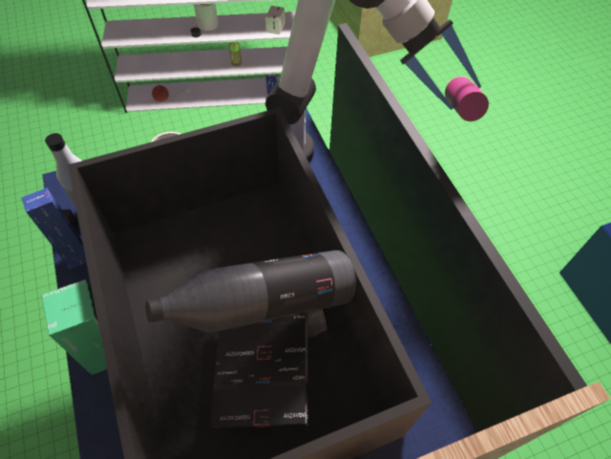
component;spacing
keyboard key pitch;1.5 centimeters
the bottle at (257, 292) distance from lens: 72.6 centimeters.
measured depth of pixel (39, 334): 179.9 centimeters.
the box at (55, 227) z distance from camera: 94.5 centimeters.
